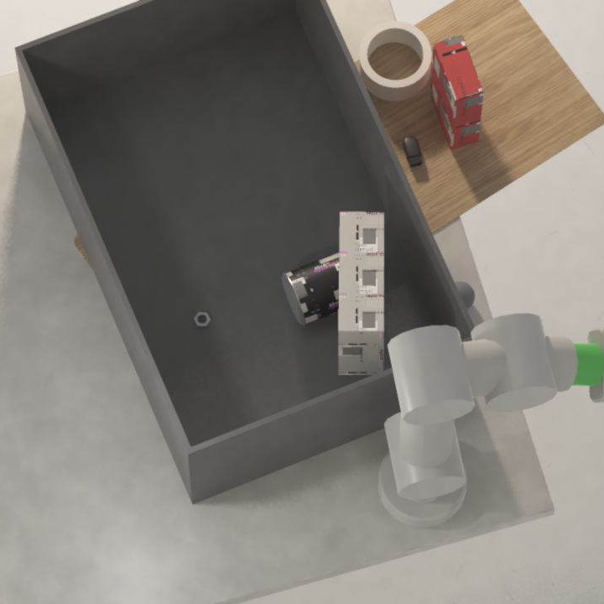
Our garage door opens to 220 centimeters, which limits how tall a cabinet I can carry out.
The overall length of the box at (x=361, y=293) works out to 21 centimeters.
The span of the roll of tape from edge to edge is 10 centimeters.
